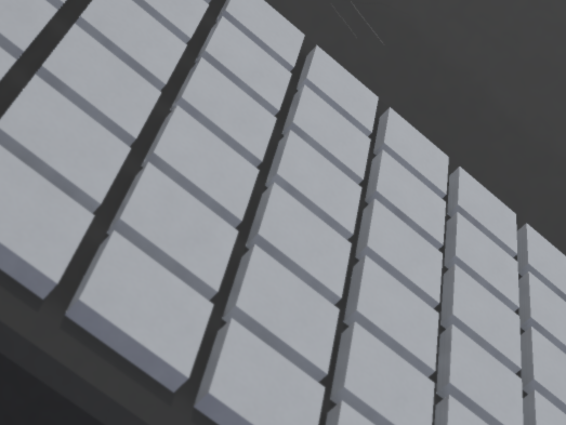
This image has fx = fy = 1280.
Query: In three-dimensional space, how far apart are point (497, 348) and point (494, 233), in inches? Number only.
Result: 1.5
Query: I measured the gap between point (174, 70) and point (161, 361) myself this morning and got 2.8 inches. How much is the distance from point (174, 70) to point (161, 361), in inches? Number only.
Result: 2.8
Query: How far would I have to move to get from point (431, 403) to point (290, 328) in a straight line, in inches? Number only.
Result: 1.1
